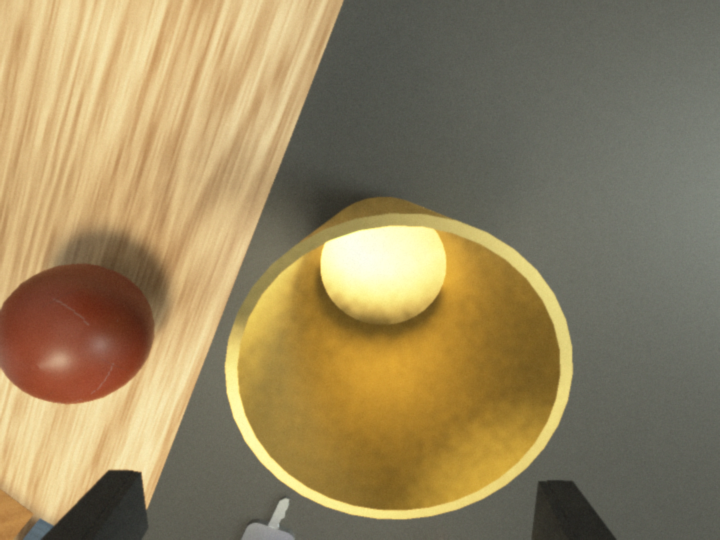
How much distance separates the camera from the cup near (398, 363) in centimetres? 19.6
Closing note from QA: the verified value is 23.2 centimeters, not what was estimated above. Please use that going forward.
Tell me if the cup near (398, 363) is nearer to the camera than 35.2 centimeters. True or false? True.
